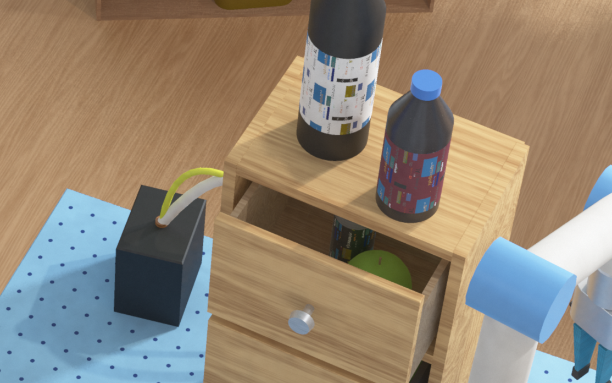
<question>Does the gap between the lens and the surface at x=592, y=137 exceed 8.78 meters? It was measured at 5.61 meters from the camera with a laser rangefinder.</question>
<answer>No</answer>
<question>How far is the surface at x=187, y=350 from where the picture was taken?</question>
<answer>The z-distance from the camera to the surface at x=187, y=350 is 3.8 meters.</answer>
